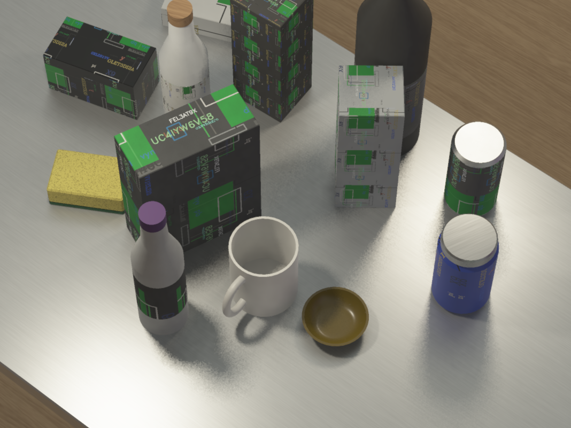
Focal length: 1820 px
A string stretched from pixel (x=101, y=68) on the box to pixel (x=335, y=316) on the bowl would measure 0.43 m.
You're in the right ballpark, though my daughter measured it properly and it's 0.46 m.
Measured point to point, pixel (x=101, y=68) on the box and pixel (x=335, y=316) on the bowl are 0.46 m apart.
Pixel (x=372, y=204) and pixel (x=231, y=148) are 0.26 m apart.
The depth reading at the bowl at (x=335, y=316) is 2.32 m.
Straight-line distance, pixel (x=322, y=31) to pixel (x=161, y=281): 1.66 m.
